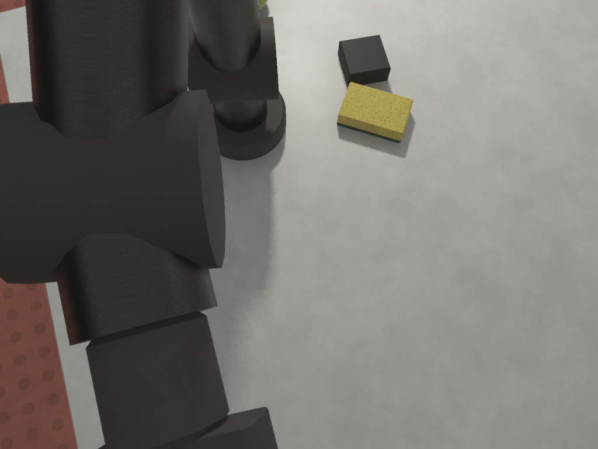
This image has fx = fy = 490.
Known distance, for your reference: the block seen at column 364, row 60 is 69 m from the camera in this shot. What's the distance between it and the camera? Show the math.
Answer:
69 m can't be right, so I'll go by the picture.
Physical size ≈ 6.5 cm
Edges: (340, 64), (386, 56)
Size in the image = √((386 − 340)² + (64 − 56)²) = 47 px
Distance from the camera = focal length × physical size / size in the image = 490 × 6.5 / 47 = 67.8 cm
